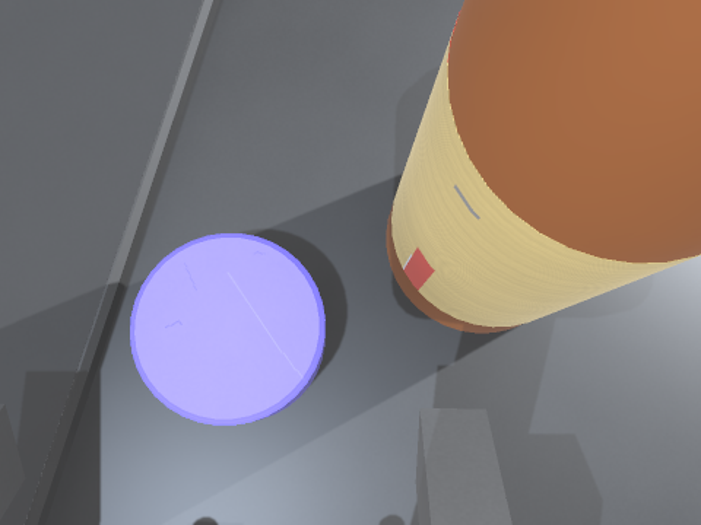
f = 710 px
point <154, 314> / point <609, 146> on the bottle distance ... 99 mm
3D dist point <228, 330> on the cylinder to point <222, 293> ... 7 mm
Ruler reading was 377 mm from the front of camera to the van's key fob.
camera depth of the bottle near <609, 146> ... 62 mm
